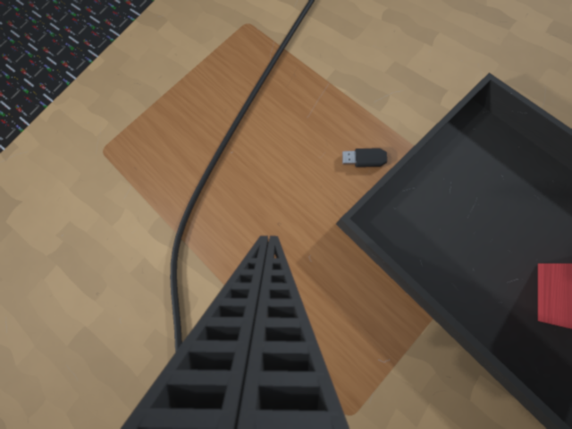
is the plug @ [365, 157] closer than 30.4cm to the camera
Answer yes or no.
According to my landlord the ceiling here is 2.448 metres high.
yes

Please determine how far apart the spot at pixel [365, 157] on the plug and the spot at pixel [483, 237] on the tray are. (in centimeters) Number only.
12.2

